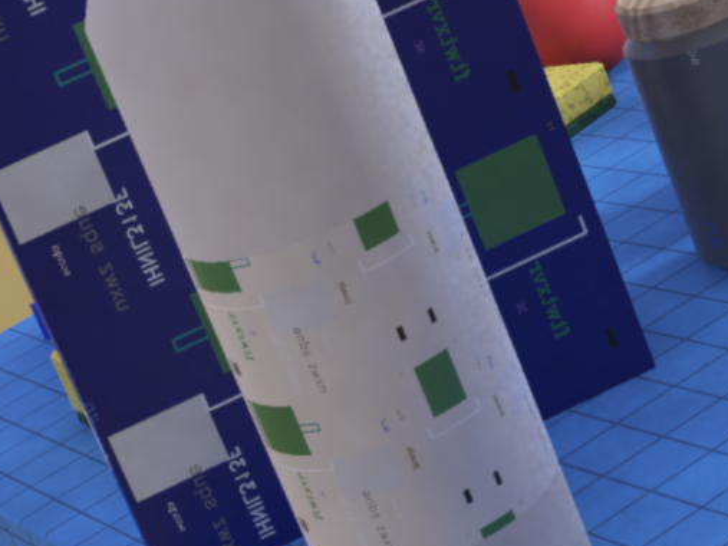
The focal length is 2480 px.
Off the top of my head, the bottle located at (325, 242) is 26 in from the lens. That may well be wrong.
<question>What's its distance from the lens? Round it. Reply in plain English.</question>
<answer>The bottle located at (325, 242) sits about 30 in away.</answer>
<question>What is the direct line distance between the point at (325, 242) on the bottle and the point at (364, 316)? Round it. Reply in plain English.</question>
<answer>It's about 1 in.</answer>
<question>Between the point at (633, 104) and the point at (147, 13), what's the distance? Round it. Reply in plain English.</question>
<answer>approx 23 in</answer>
